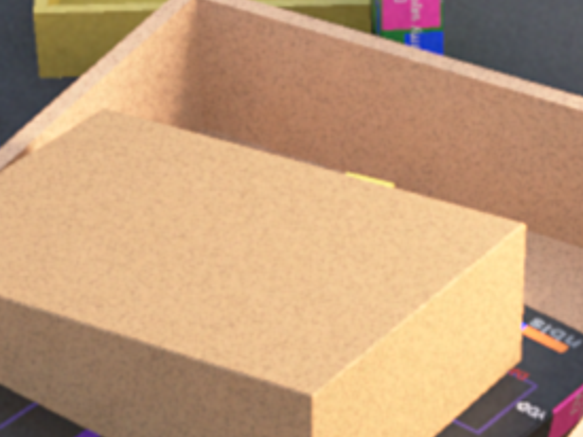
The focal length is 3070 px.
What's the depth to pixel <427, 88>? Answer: 1.333 m
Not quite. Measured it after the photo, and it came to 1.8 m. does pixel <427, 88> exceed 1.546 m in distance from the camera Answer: yes
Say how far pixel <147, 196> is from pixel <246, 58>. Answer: 0.262 m
